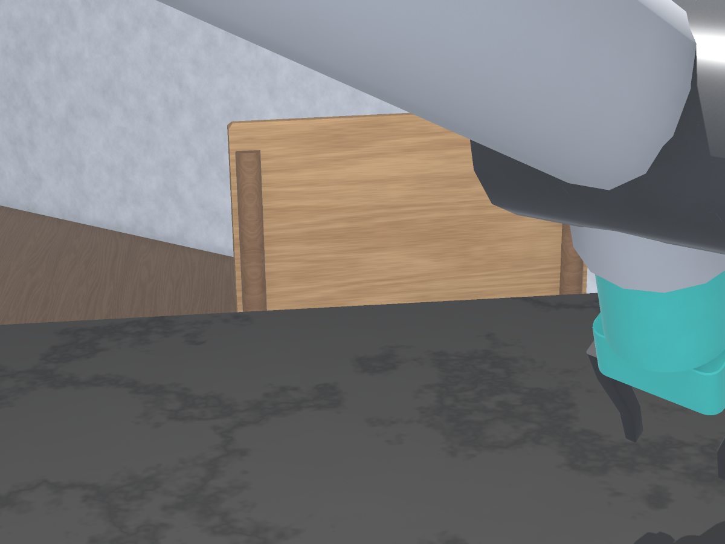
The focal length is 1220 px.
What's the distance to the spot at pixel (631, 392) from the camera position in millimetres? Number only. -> 697
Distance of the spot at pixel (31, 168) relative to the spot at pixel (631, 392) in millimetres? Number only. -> 3618
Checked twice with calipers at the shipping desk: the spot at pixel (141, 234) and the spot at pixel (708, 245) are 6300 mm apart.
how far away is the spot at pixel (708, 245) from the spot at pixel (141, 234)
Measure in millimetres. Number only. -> 6300
